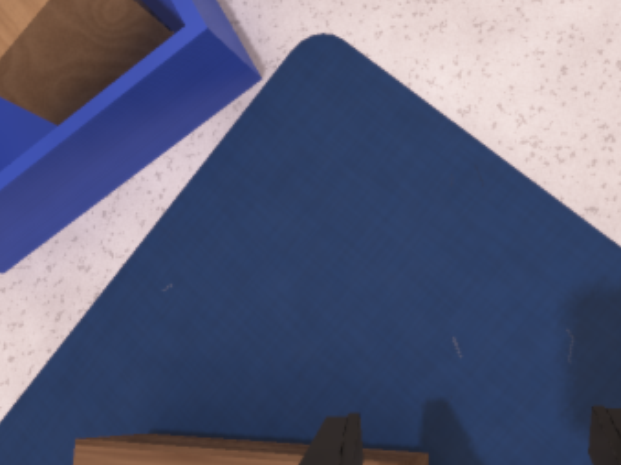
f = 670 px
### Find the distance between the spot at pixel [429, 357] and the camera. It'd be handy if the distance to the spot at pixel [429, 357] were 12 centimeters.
Roughly 18.3 centimeters from the viewpoint.

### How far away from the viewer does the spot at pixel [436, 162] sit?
About 19.5 centimeters from the camera.

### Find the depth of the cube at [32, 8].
That's 20.5 centimeters.

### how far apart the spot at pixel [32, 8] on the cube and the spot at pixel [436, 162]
About 11.9 centimeters apart.

